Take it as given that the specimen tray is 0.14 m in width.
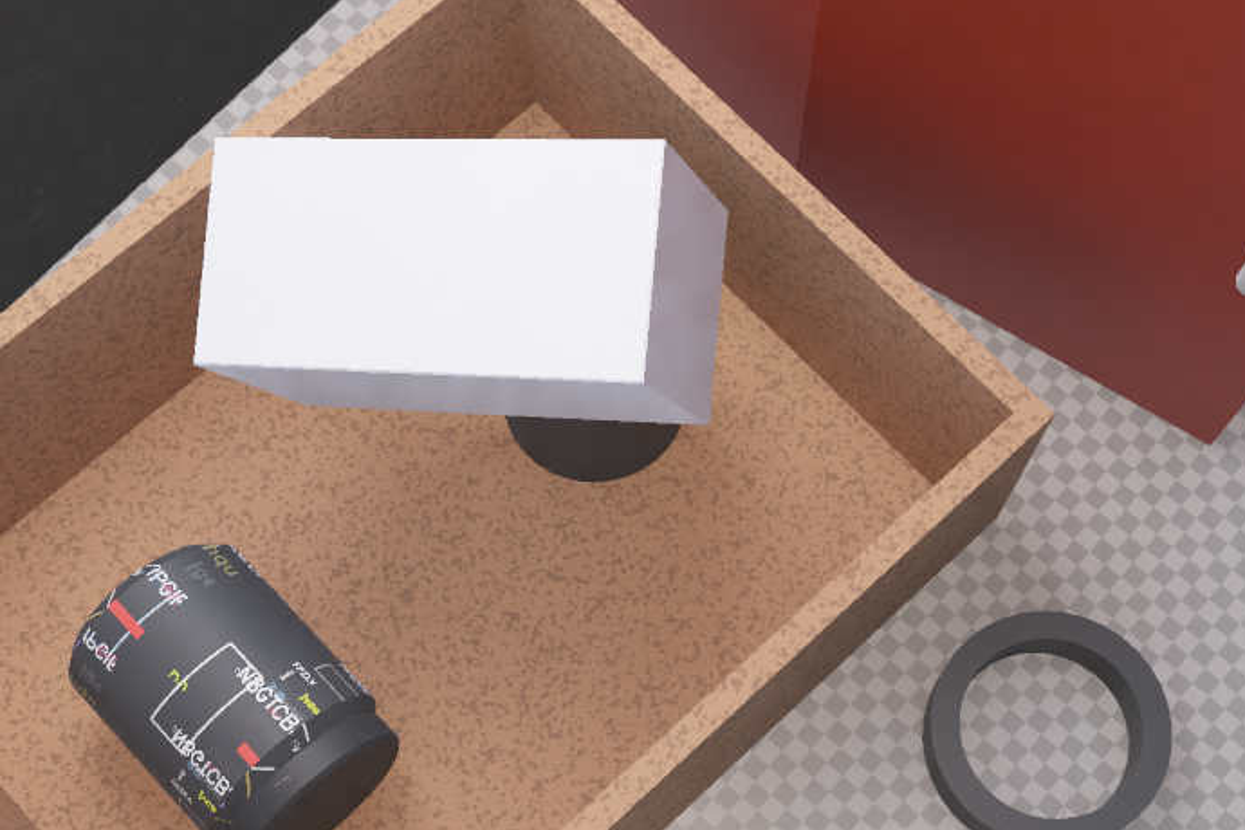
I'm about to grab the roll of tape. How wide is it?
0.099 m
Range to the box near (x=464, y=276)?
0.596 m
